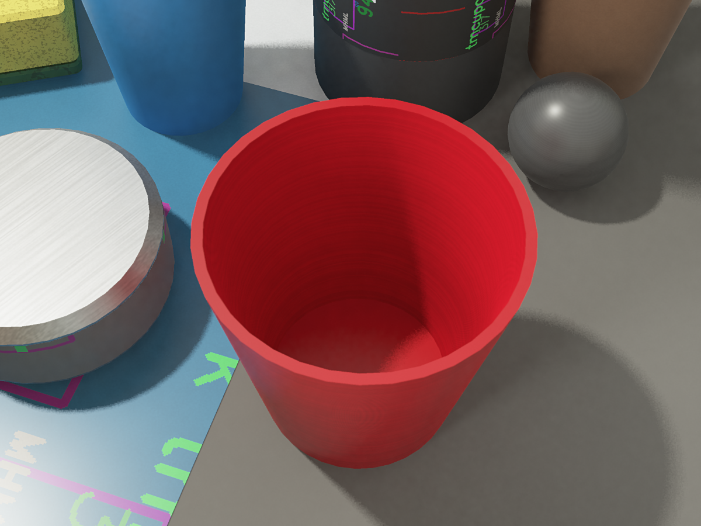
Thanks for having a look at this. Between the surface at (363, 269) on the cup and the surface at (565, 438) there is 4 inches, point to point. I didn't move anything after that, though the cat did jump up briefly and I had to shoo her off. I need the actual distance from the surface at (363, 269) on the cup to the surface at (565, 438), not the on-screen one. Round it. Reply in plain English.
In the real scene, the surface at (363, 269) on the cup and the surface at (565, 438) are separated by 4 inches, point to point.
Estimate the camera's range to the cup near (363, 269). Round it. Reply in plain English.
The depth of the cup near (363, 269) is 16 inches.
